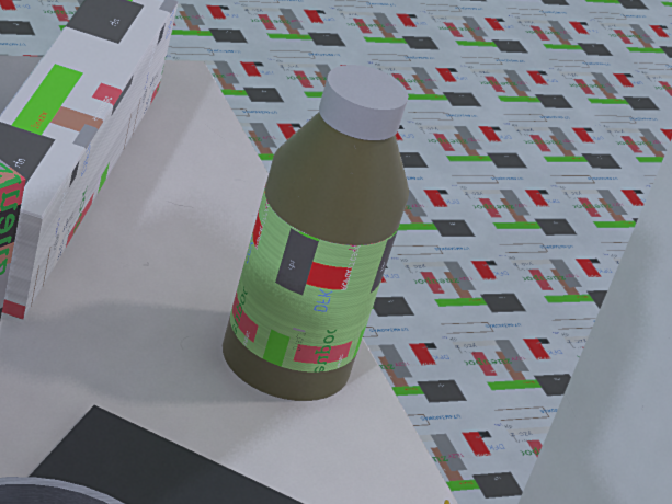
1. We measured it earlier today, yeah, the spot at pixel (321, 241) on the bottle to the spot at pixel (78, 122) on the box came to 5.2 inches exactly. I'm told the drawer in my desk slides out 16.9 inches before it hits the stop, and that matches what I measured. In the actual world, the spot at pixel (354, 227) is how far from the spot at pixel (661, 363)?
18.5 inches
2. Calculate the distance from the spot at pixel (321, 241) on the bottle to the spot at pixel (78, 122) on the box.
5.2 inches
